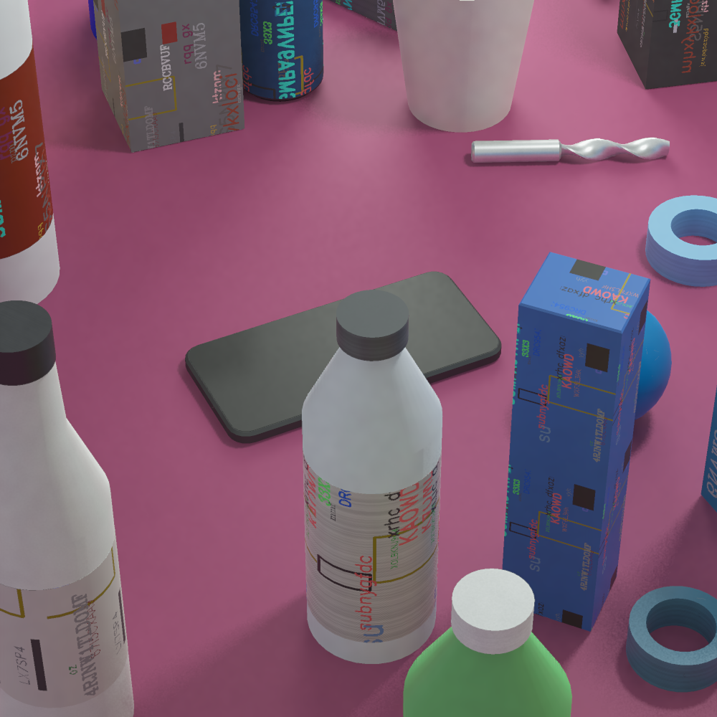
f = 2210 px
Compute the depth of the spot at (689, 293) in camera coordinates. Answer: 1206 millimetres.
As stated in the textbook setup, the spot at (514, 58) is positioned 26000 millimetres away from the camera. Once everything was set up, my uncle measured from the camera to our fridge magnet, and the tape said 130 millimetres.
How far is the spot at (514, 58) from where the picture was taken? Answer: Roughly 1290 millimetres. The 26000 millimetres figure must have the wrong number or unit.
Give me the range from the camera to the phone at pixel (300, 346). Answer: 1162 millimetres.
